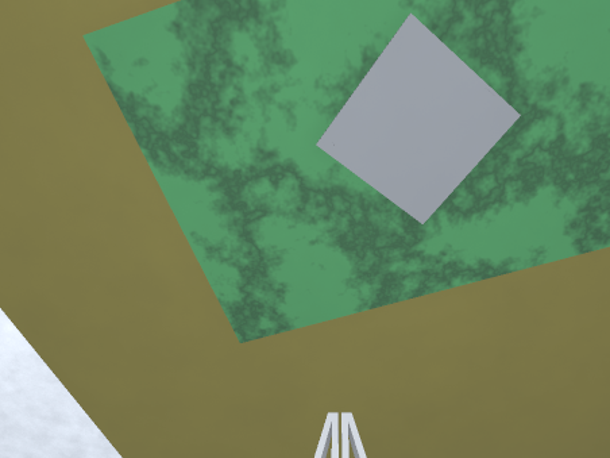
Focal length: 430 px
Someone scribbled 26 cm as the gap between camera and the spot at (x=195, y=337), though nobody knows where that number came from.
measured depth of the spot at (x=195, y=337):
34 cm
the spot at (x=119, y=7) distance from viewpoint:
25 cm
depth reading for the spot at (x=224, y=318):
33 cm
